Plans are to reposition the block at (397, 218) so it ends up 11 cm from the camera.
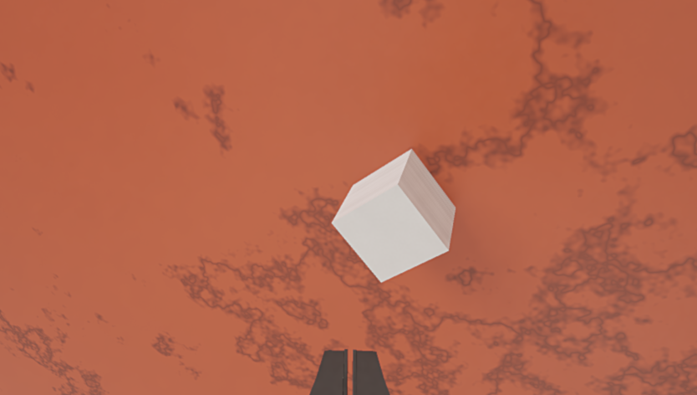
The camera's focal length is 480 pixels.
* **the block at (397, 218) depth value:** 15 cm
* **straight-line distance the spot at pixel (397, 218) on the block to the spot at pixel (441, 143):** 3 cm
